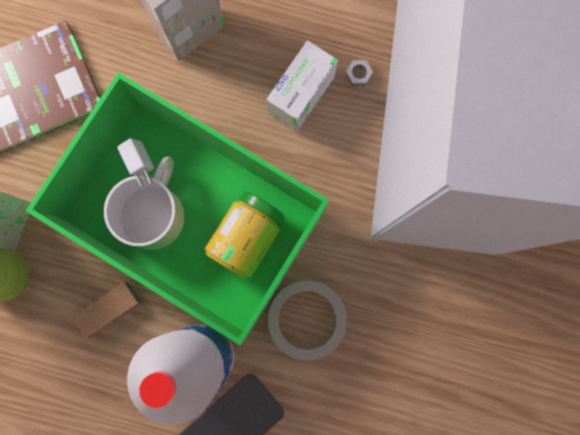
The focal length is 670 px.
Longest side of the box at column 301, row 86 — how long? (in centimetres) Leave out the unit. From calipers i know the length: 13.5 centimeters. 13.5
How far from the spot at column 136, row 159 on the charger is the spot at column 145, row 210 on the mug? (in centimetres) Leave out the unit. 14.1
